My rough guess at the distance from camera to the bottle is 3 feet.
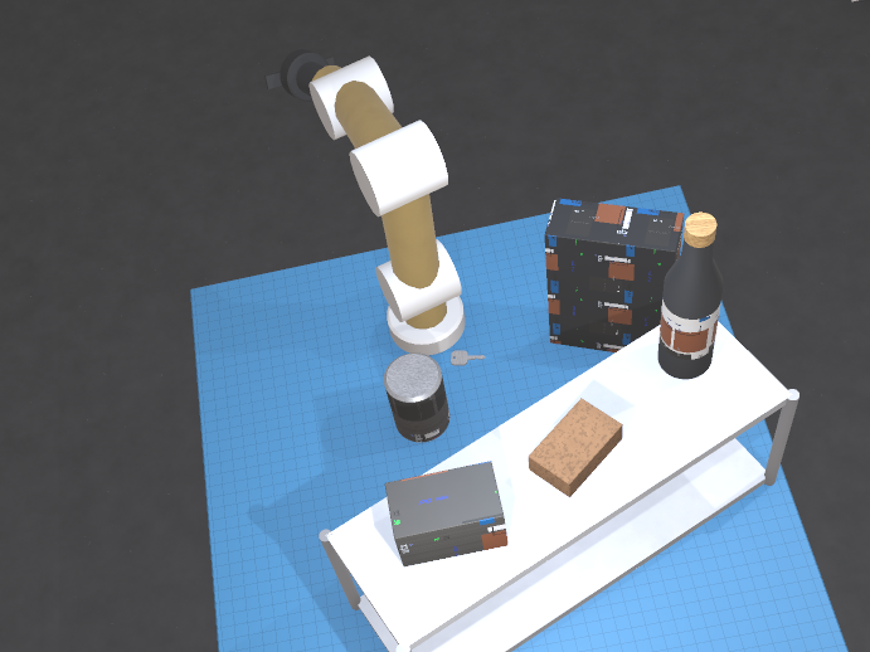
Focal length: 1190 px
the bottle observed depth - 4 feet
